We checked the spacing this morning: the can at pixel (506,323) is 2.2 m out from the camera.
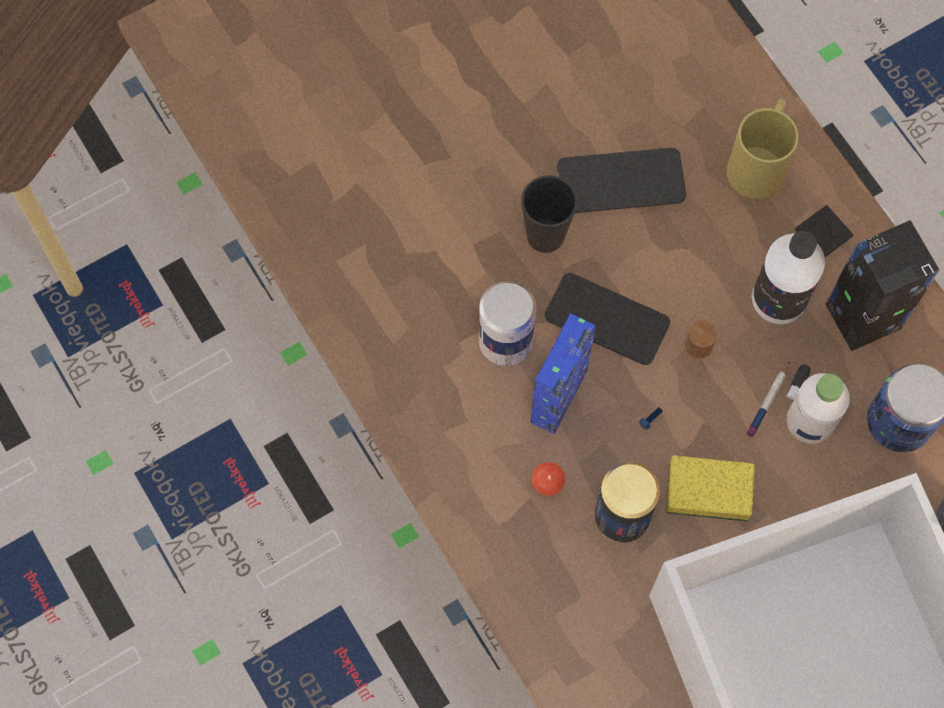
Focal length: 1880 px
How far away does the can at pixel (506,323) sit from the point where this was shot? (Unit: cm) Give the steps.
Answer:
Depth = 220.0 cm (your figure)
There's nothing to calculate: the depth is 220.0 cm.
